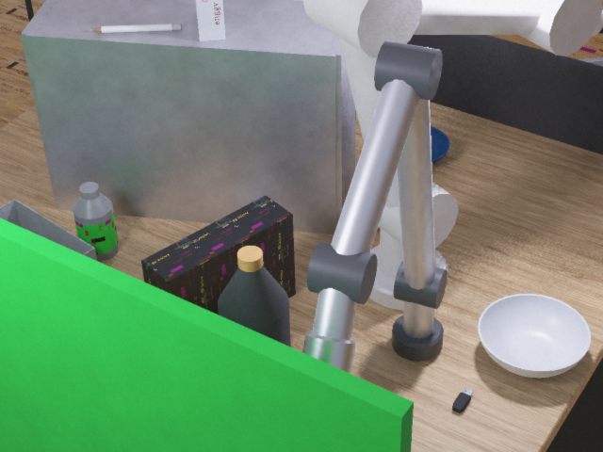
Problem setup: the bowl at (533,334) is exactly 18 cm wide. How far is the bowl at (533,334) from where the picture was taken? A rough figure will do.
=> Around 190 cm.
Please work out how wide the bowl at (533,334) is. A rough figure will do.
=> 18 cm.
